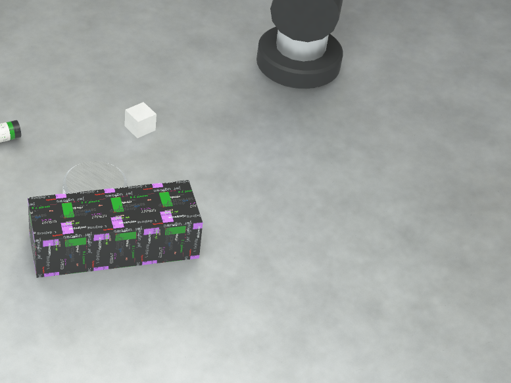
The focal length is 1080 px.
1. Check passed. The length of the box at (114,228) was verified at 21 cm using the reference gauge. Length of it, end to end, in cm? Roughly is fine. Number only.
21
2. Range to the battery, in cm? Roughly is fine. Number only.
150
